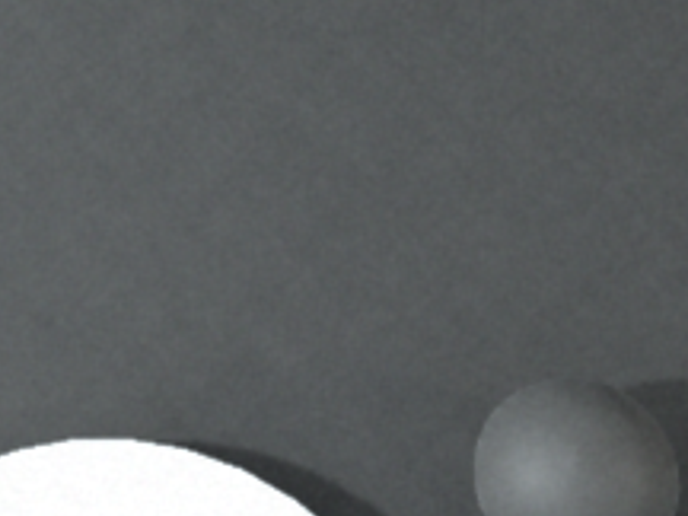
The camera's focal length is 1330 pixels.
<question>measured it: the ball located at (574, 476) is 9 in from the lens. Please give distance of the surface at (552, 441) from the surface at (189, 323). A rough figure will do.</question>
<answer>I get 3 in.</answer>
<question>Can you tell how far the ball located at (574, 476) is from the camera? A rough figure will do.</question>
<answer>Depth: 9 in.</answer>
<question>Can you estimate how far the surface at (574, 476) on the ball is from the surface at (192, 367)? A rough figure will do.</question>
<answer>3 in</answer>
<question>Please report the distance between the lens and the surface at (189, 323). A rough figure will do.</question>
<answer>The camera is 11 in from the surface at (189, 323).</answer>
